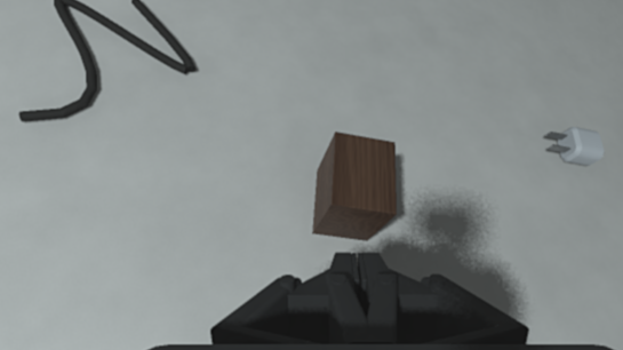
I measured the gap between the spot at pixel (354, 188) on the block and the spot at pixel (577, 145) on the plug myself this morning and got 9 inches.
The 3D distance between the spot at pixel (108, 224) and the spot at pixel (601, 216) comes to 15 inches.
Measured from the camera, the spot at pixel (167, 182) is 11 inches away.
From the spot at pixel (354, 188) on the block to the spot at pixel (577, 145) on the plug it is 9 inches.
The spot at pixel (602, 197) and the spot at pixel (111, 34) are 17 inches apart.
